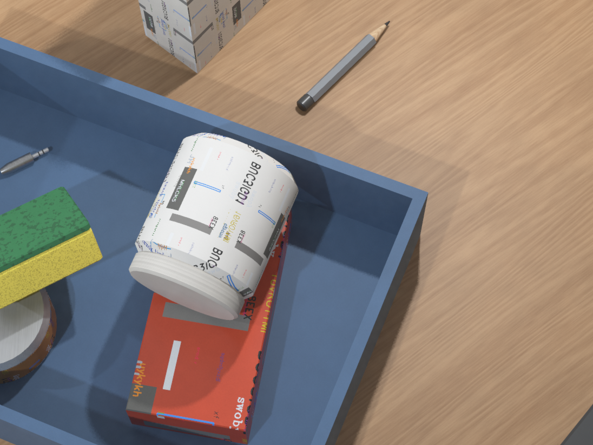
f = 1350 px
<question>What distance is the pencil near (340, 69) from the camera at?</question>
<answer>106.8 cm</answer>
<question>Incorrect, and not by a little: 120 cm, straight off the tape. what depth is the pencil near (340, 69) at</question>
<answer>120 cm</answer>
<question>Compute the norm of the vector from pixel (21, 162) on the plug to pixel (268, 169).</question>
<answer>26.4 cm</answer>
